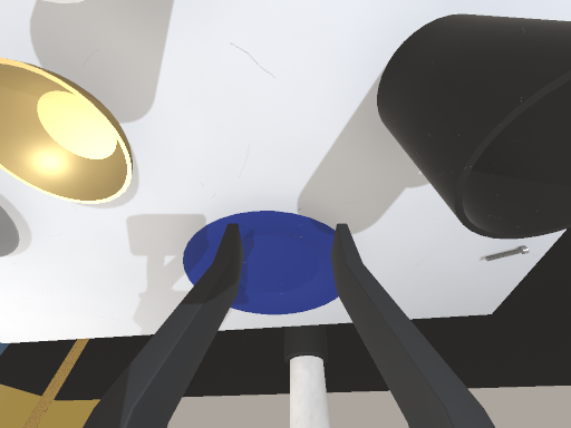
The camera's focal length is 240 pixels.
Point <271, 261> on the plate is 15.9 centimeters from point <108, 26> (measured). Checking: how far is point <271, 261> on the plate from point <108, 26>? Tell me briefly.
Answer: The Euclidean distance from point <271, 261> on the plate to point <108, 26> measures 15.9 centimeters.
